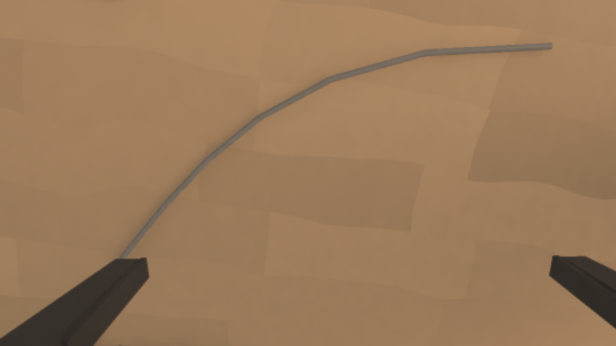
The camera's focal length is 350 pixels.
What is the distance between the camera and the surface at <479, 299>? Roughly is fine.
approx. 0.23 meters
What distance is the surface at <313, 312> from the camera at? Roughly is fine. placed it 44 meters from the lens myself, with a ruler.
Roughly 0.23 meters. The 44 meters figure must have the wrong number or unit.
